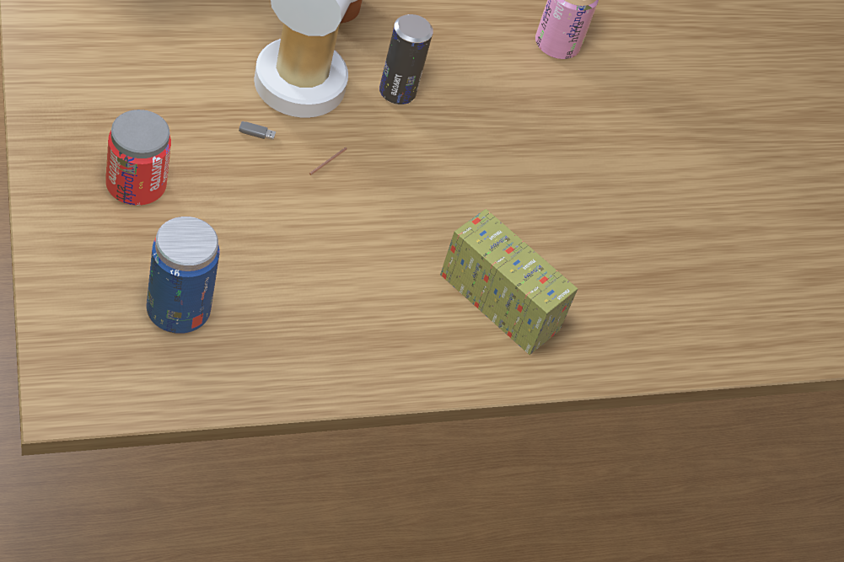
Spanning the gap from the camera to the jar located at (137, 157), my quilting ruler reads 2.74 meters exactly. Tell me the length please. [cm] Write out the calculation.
Distance from the camera: about 274.0 cm (your figure)
Opposite edges: (135, 205), (141, 110)
Apparent size = sqrt((141 - 135)^2 + (205 - 110)^2) = 95 px
Focal length: about 1640 px
Physical size = distance from the camera * apparent size / focal length = 274.0 * 95 / 1640 = 15.9 cm
